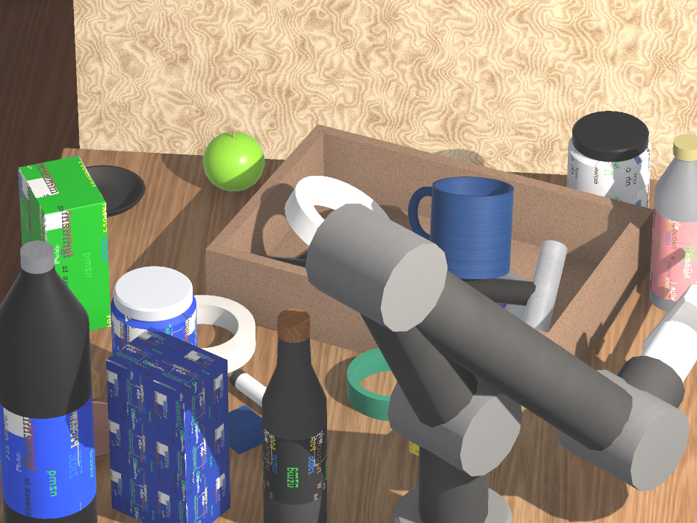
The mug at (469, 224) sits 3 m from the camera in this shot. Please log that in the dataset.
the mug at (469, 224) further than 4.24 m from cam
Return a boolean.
False
